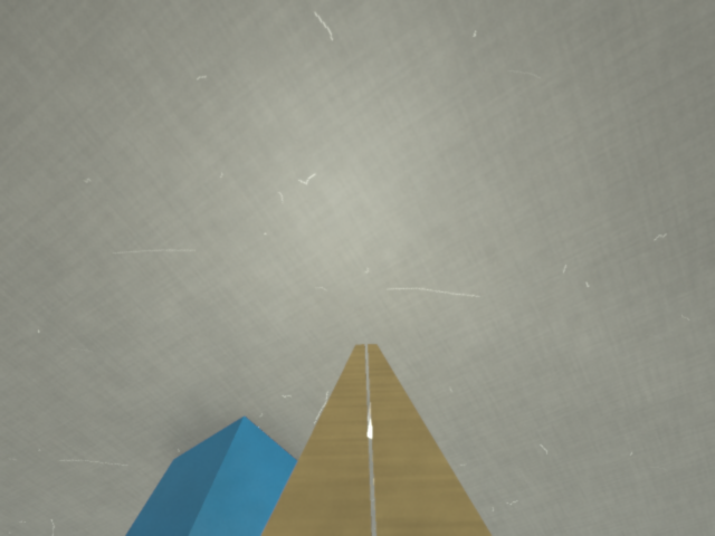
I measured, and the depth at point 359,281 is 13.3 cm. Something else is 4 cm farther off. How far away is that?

17.3 cm

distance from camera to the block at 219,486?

13 cm

